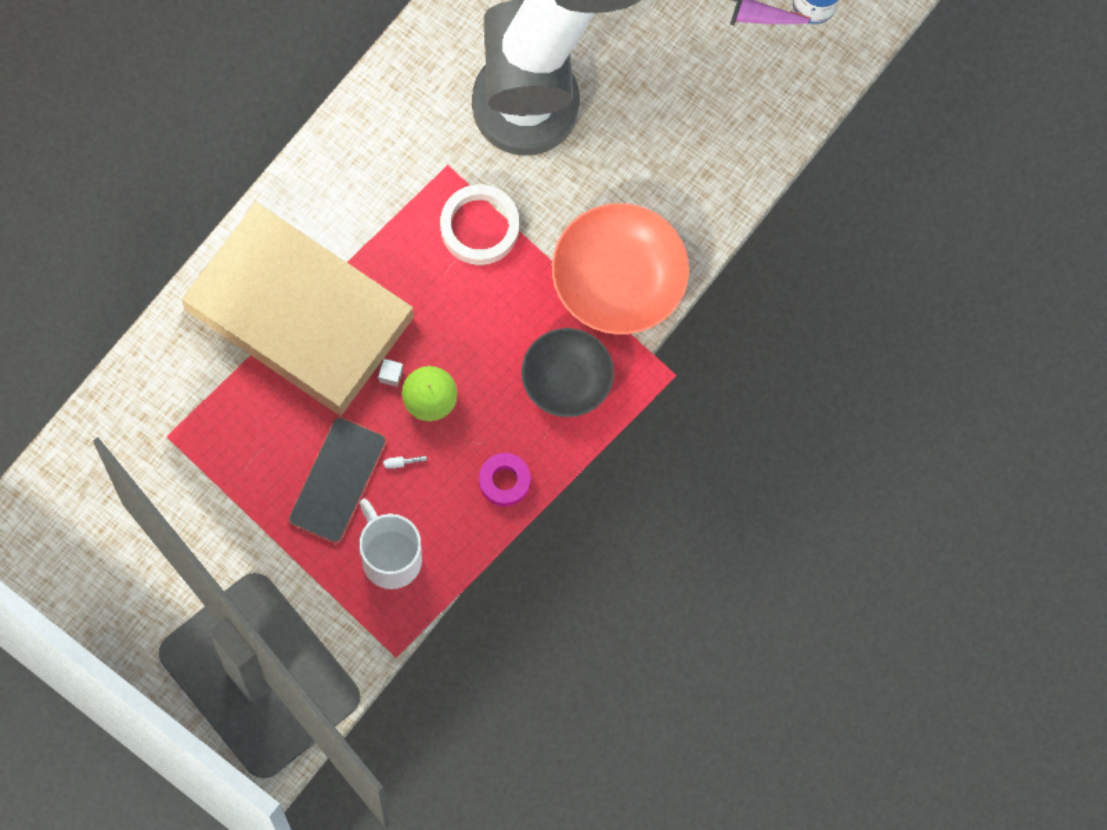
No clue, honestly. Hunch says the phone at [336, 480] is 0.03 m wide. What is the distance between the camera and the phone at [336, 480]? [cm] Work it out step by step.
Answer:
Actual span ~ 7.4 cm
Opposite edges: (310, 467), (363, 492)
Span in the image = sqrt((363 - 310)**2 + (492 - 467)**2) = 59 px
Focal length ~ 3080 px
Distance = focal length * actual span / span in the image = 3080 * 7.4 / 59 = 386.3 cm
